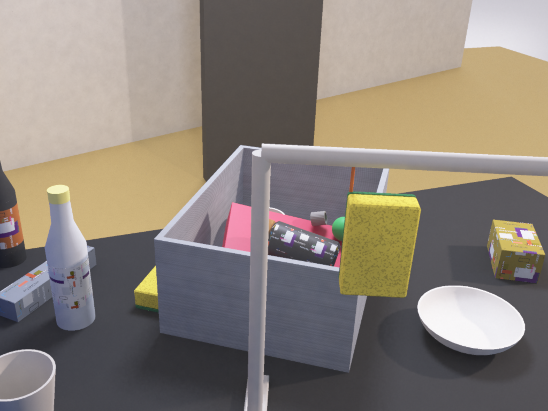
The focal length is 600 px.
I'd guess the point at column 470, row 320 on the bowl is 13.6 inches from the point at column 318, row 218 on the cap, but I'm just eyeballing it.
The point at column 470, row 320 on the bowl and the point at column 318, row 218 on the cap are 11.9 inches apart.
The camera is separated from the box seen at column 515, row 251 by 43 inches.
